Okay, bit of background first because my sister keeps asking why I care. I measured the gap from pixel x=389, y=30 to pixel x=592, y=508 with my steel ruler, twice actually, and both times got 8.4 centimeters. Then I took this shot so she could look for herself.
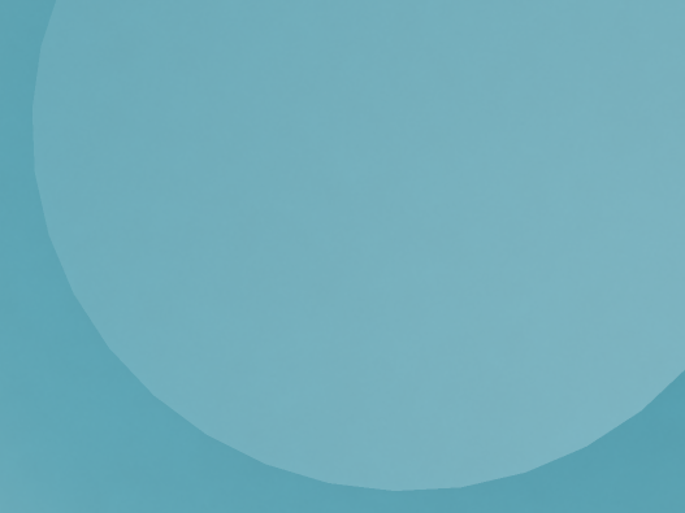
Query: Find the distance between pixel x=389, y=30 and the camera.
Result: 58.2 centimeters
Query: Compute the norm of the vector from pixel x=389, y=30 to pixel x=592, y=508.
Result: 8.4 centimeters
